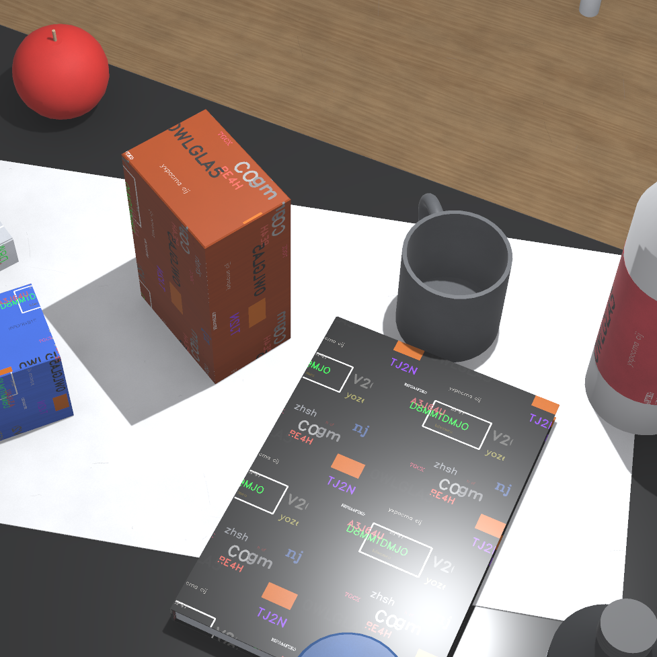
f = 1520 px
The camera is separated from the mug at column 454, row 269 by 109.9 centimetres.
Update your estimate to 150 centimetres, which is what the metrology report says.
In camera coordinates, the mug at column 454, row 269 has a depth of 150 centimetres.
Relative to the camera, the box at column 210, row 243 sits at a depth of 126.7 centimetres.
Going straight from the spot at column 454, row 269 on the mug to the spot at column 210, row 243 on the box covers 32.2 centimetres.
